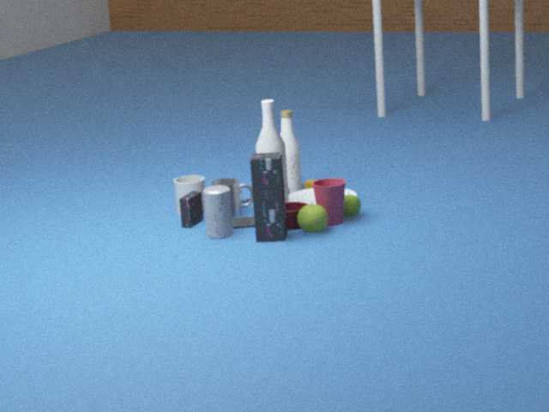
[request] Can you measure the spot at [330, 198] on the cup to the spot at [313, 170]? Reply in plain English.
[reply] About 0.6 m apart.
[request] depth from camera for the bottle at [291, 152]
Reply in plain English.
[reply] That's 3.47 m.
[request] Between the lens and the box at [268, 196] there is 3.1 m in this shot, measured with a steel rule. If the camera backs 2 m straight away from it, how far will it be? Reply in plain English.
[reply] Going by the figure you gave, it's 5.1 m.
